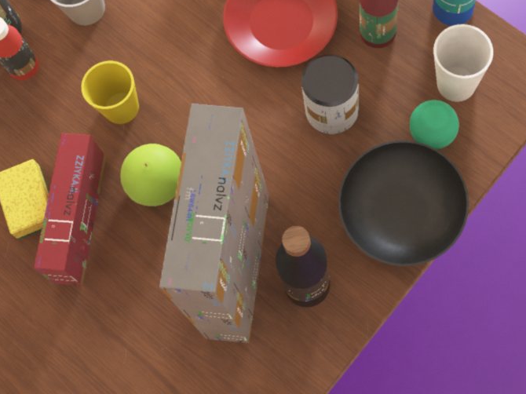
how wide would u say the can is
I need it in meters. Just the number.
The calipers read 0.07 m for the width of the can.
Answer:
0.07
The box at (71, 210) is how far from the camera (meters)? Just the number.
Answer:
1.25
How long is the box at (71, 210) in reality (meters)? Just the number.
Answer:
0.19
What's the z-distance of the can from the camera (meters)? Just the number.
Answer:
1.29
